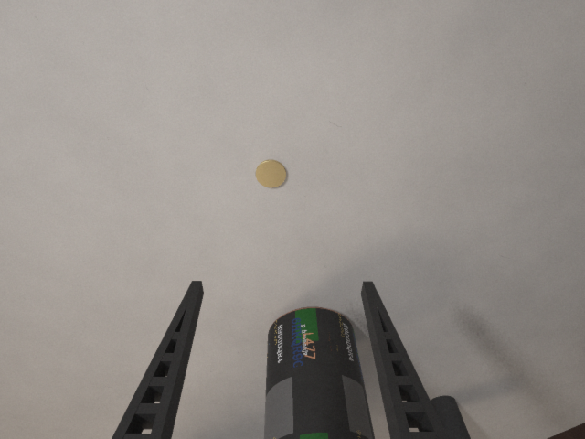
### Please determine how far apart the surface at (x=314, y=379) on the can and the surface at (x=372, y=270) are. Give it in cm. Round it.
9 cm

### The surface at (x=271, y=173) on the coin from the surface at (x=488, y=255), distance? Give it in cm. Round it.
17 cm

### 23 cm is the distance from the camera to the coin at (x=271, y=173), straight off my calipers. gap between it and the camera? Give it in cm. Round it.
23 cm

